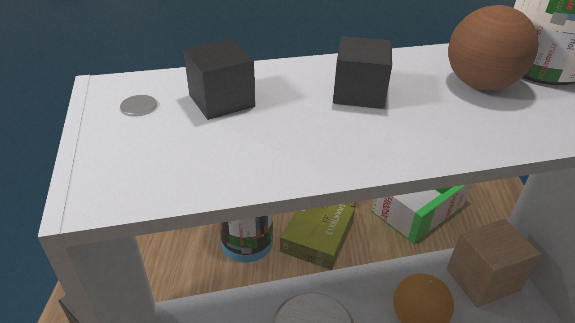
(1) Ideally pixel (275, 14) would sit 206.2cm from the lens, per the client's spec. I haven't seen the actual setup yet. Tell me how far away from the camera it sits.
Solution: about 282.2cm
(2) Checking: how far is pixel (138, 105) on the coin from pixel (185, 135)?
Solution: about 4.6cm
